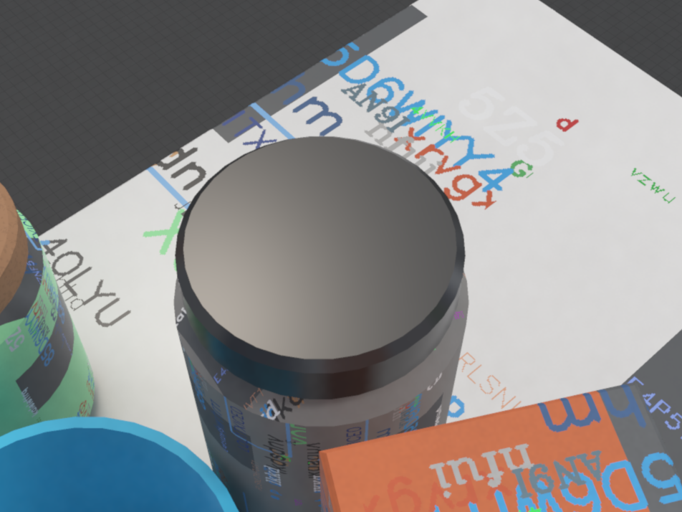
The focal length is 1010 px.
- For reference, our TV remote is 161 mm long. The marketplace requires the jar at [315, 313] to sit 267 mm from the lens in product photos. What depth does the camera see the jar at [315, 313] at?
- About 200 mm.
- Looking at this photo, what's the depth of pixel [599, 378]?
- About 356 mm.
